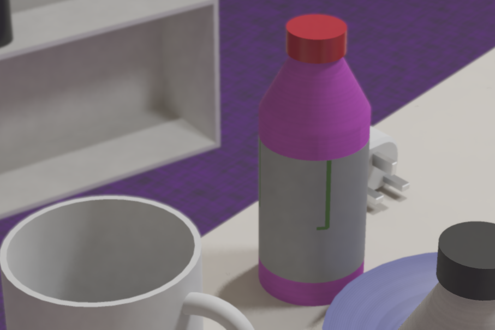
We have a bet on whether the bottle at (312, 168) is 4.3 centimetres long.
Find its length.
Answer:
Looks like 15.4 centimetres.
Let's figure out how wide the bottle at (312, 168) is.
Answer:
Around 5.6 centimetres across.
